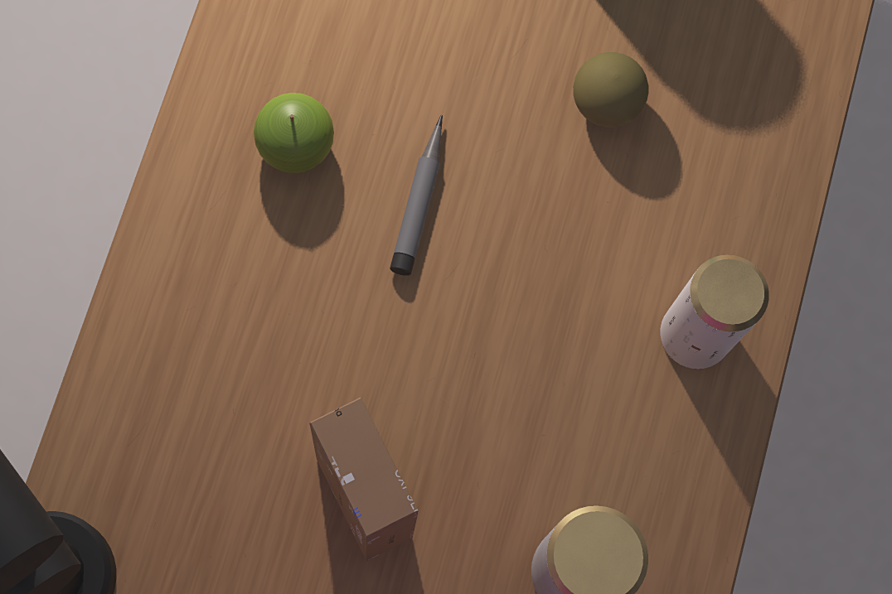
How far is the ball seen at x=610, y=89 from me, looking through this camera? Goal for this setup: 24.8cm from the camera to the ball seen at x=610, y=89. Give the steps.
Physical size ≈ 5.6 cm
Endpoints: (577, 106), (644, 72)
Apparent size = √((644 − 577)² + (106 − 72)²) = 75 px
Focal length ≈ 1740 px
Depth = focal length × physical size ÷ apparent size = 1740 × 5.6 ÷ 75 = 129.9 cm
